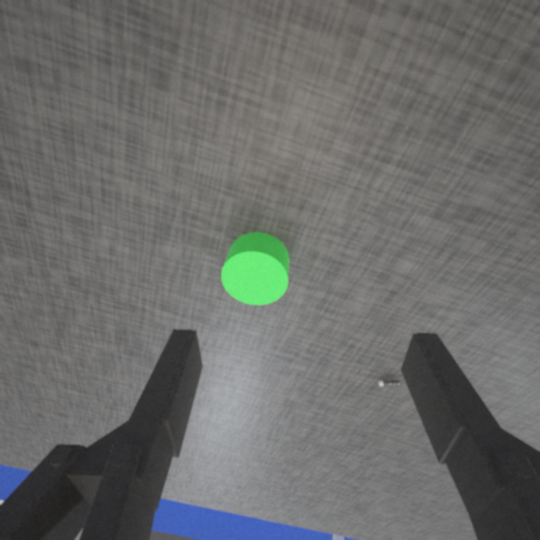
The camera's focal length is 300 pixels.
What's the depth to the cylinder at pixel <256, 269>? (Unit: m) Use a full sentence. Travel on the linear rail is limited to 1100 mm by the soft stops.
The cylinder at pixel <256, 269> has a depth from the camera of 0.229 m.
